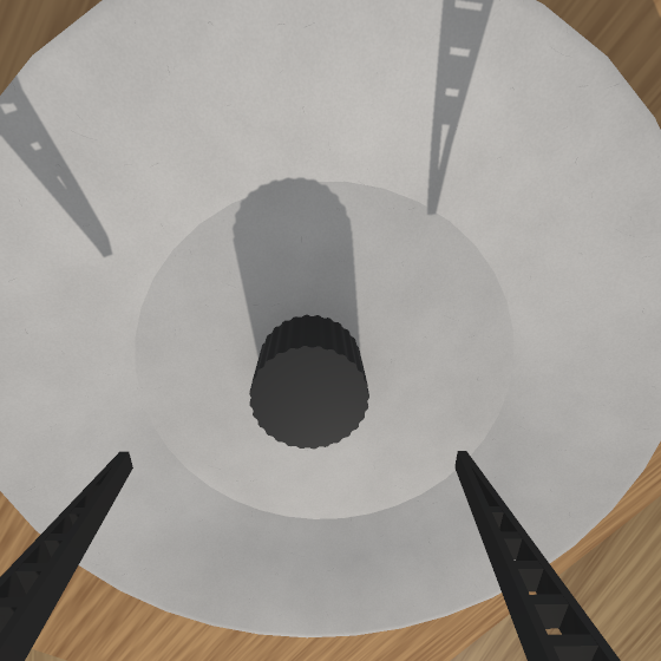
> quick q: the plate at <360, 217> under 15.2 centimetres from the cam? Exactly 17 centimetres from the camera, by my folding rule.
no
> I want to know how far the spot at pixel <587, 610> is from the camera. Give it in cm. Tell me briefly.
The spot at pixel <587, 610> has a depth from the camera of 28.5 centimetres.
